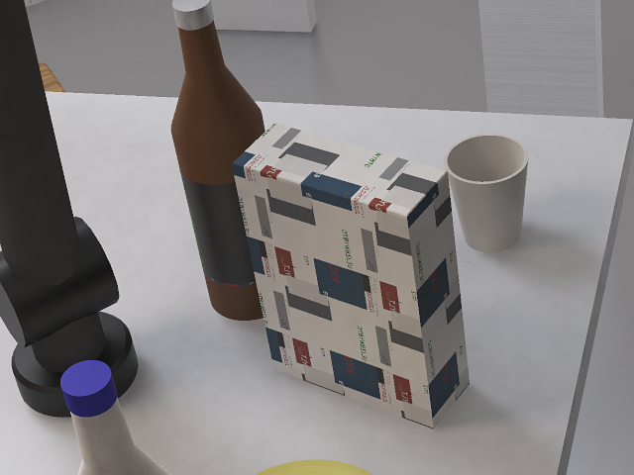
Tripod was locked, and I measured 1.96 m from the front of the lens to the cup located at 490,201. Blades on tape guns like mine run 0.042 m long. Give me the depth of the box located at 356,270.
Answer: 1.71 m.
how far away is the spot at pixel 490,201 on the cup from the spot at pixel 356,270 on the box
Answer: 0.31 m.
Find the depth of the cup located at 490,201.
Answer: 1.96 m.
